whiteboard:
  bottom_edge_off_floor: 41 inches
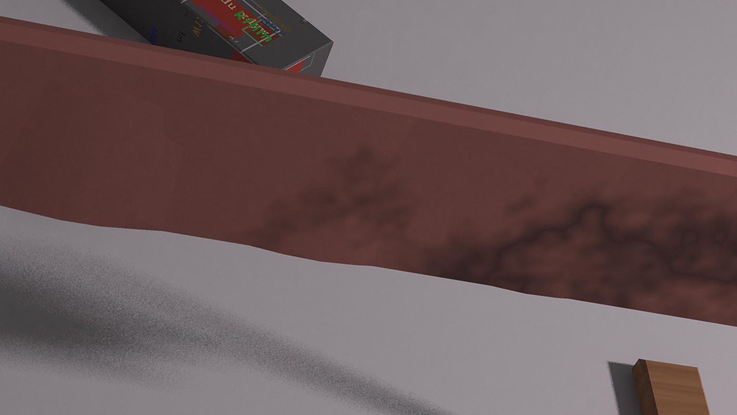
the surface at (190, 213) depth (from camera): 19.5 inches
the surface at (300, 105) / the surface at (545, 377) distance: 10.8 inches
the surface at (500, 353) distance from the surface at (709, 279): 7.1 inches
